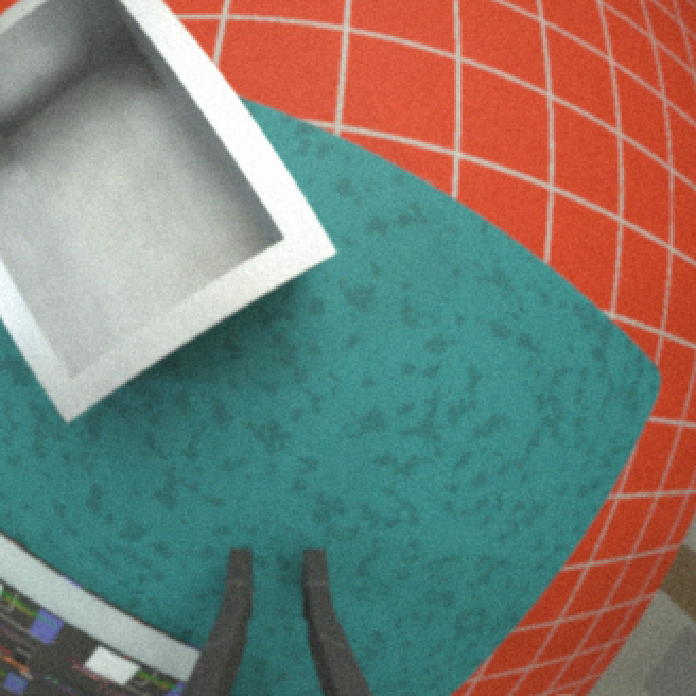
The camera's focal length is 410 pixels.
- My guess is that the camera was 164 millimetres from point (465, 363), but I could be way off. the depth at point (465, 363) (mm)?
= 141
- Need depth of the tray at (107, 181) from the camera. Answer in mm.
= 105
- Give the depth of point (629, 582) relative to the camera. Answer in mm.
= 193
